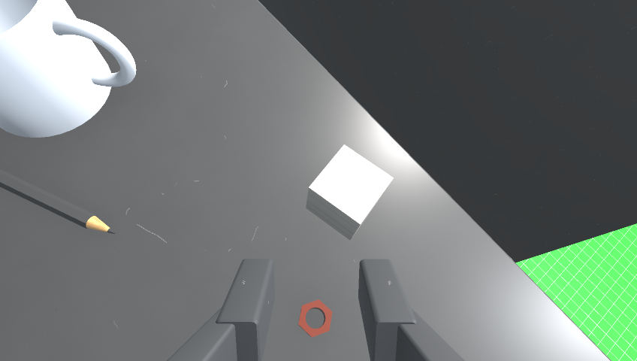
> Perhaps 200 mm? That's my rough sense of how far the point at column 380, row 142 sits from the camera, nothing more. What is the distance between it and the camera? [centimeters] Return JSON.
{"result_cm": 28.6}
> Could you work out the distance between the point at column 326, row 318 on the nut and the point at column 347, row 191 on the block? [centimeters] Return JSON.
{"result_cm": 7.9}
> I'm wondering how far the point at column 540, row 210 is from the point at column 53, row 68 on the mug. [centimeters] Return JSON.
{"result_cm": 64.6}
